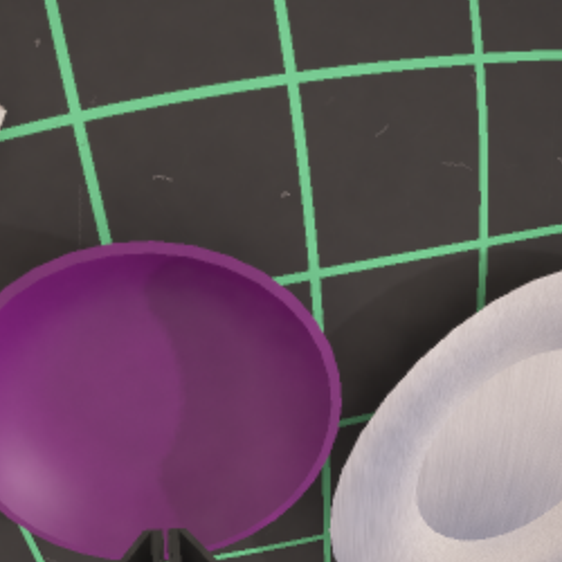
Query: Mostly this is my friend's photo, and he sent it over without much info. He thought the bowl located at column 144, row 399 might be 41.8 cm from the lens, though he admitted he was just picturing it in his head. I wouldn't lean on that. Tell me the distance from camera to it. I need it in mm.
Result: Approximately 176 mm
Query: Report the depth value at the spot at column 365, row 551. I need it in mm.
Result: Approximately 215 mm
